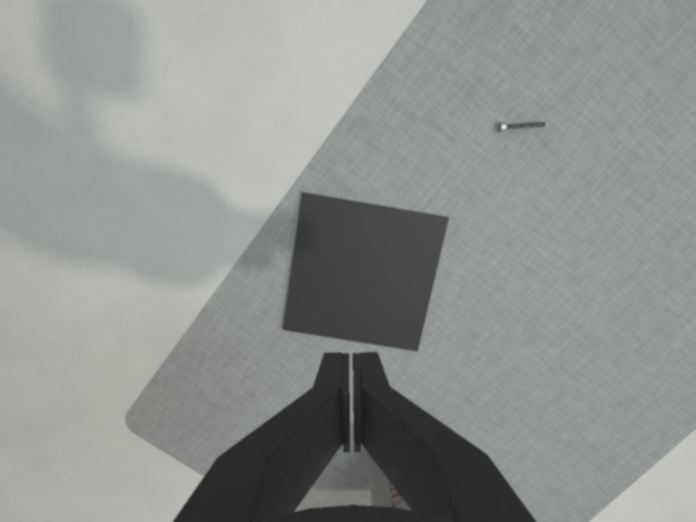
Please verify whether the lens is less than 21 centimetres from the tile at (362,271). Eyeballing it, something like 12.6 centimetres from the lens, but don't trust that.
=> No.
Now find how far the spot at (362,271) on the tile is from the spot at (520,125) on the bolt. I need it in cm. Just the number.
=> 12.2
